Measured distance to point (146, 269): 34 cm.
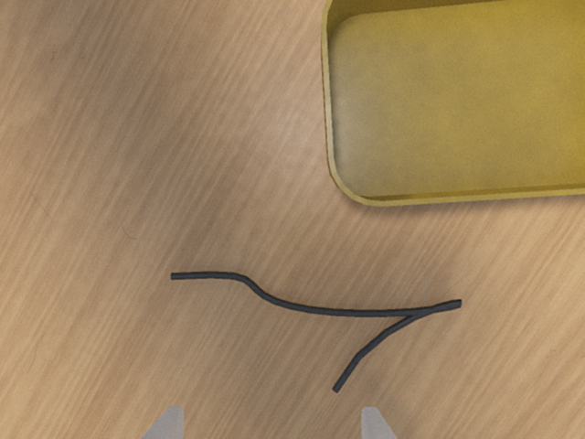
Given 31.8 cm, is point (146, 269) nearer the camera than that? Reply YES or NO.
NO

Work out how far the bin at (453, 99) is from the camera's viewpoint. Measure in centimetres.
About 30.7 cm

